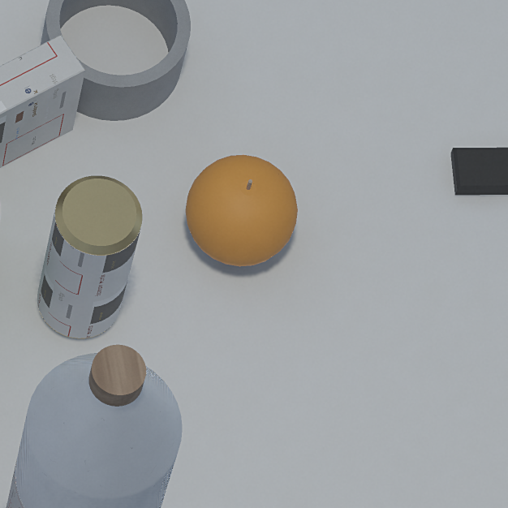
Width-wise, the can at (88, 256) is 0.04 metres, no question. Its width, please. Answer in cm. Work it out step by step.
Physical span = 4.0 cm (from the question)
So the width is 4.0 cm.
